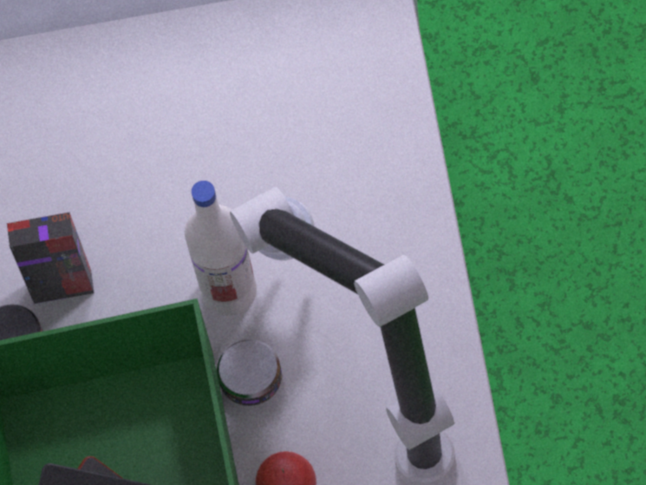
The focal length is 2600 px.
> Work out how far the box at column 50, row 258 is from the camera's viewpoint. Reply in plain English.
Maybe 3.44 meters.
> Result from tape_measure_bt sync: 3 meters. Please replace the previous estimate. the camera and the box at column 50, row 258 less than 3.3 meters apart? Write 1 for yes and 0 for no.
1
